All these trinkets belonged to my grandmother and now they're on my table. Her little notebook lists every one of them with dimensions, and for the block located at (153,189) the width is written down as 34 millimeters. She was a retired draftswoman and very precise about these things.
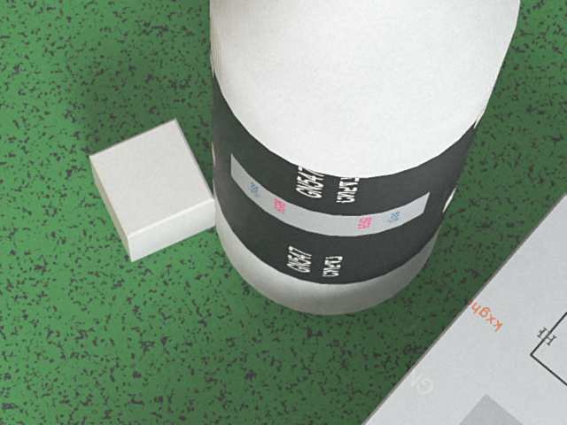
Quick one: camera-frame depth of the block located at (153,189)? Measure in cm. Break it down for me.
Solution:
Actual size = 3.4 cm (from the question)
Edges: (107, 210), (199, 169)
Apparent size = √((199 − 107)² + (210 − 169)²) = 101 px
Focal length ≈ 1990 px
Distance = focal length × actual size / apparent size = 1990 × 3.4 / 101 = 67.0 cm
